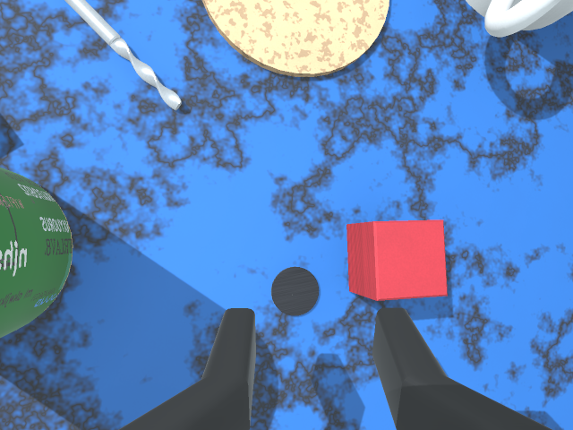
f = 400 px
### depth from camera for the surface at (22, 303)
4.8 inches.

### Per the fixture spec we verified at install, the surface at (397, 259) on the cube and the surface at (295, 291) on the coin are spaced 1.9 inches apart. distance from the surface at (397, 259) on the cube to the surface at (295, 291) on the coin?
1.9 inches.

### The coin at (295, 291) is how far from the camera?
7 inches.

